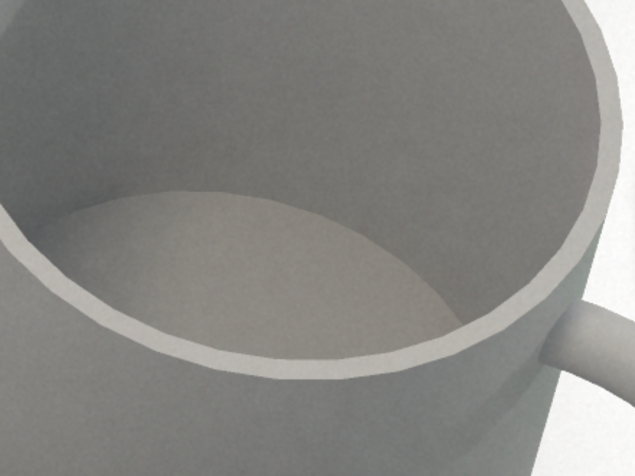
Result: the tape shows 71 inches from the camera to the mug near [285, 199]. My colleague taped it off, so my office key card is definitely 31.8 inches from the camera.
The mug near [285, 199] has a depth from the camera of 71 inches.
